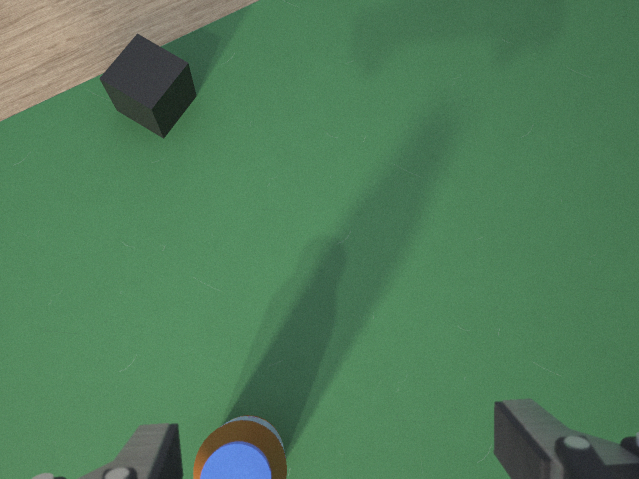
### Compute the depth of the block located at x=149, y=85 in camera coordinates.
13.9 inches

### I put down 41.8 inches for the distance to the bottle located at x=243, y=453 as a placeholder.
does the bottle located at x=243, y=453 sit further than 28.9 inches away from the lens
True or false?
false

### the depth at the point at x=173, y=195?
14.9 inches

